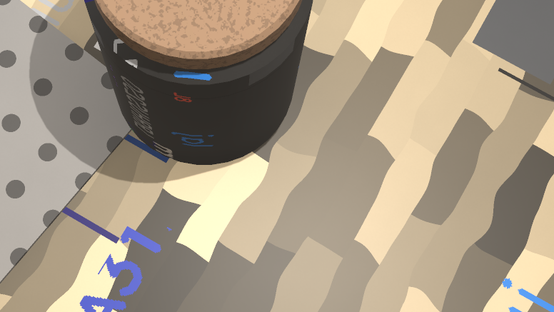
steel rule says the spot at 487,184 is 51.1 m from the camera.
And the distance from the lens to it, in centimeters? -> I think there's been a mix-up: it looks like 51.1 cm, not 51.1 m.
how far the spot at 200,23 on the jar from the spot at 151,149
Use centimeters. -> 15.4 cm
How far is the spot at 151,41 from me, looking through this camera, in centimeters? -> 36 cm
